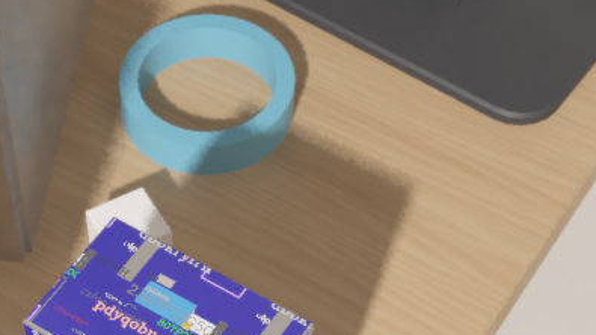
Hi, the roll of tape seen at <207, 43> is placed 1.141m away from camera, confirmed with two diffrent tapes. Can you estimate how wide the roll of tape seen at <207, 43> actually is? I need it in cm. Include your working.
Distance = 114.1 cm (given)
Edges: (121, 95), (293, 95)
Size in the image = 293 − 121 = 172 px
Focal length ≈ 1560 px
Physical size = distance × size in the image ÷ focal length = 114.1 × 172 ÷ 1560 = 12.6 cm
